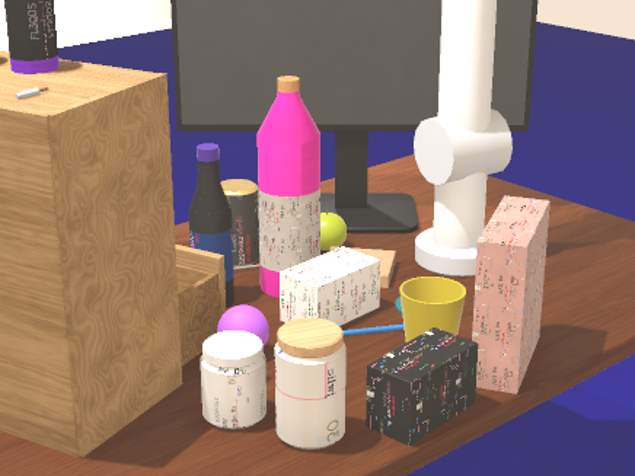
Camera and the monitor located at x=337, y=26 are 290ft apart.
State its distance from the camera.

About 6.1ft, going by the photo. Is 290ft a typo?

